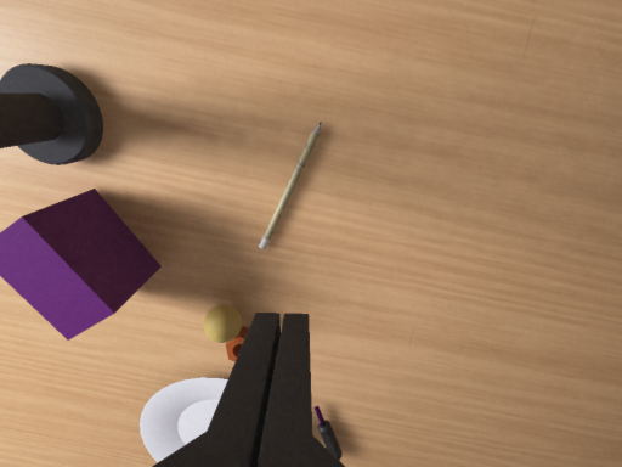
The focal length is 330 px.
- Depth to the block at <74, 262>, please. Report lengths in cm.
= 29.3
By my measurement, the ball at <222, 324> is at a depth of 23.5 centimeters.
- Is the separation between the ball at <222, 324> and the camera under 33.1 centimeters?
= yes
